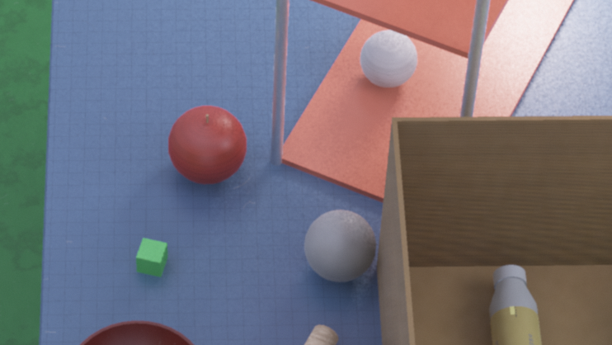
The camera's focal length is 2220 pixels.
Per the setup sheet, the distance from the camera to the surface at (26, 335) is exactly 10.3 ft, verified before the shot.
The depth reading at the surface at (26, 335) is 10.3 ft.
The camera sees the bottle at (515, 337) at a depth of 7.4 ft.
